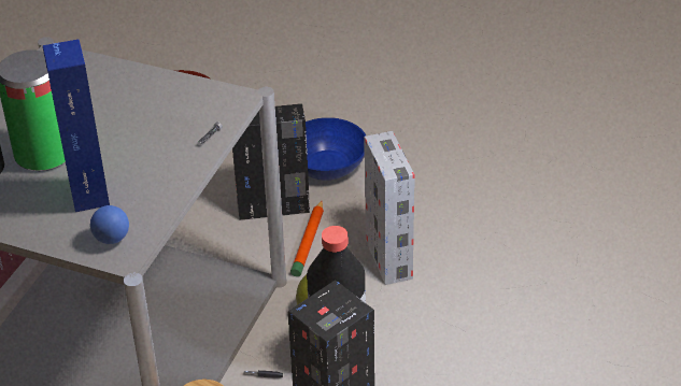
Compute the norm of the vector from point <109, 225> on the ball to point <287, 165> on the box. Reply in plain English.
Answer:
Around 50 centimetres.
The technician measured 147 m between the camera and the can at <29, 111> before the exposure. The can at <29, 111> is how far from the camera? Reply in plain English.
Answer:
147 m can't be right. It looks like about 147 centimetres.
